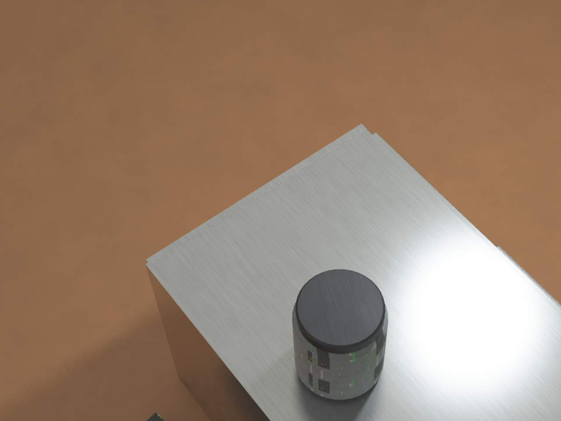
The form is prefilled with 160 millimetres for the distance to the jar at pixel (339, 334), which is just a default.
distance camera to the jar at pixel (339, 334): 880 millimetres
